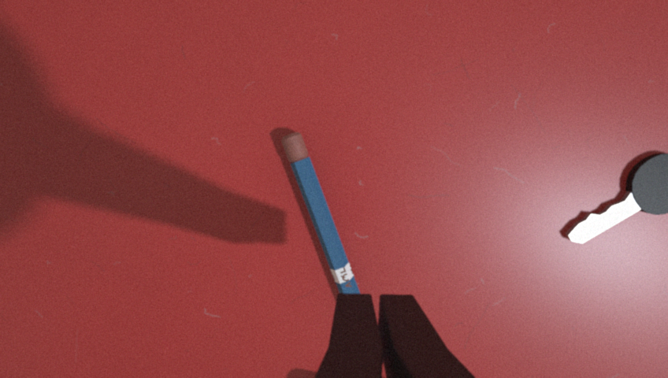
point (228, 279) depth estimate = 0.139 meters.
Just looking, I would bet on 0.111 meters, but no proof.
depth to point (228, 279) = 0.139 meters.
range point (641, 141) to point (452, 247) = 0.078 meters.
